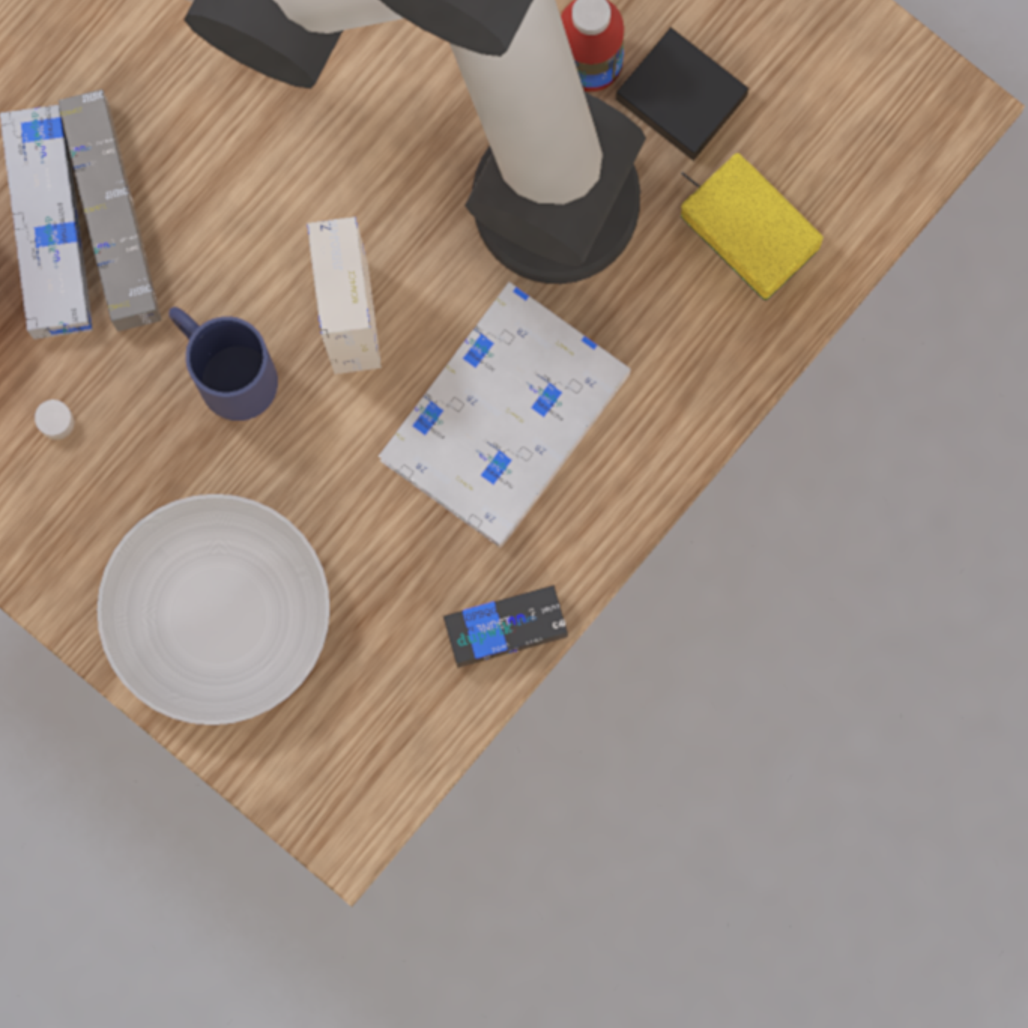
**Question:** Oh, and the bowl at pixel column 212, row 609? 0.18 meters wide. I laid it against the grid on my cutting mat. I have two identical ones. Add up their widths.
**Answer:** 0.36 meters

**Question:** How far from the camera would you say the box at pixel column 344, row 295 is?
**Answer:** 2.98 meters

